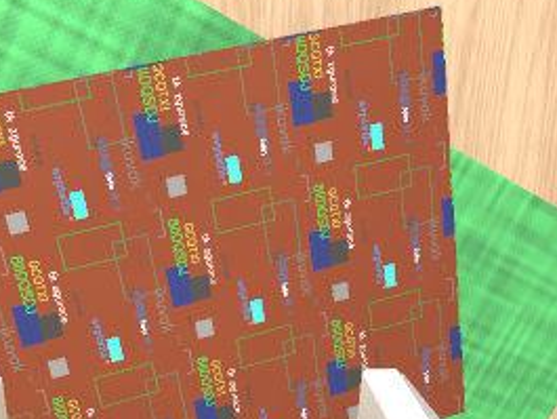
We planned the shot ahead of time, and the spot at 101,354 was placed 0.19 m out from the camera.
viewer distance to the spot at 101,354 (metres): 0.19
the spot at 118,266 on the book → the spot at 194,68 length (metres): 0.07
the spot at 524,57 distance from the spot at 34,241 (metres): 0.19
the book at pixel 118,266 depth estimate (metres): 0.19
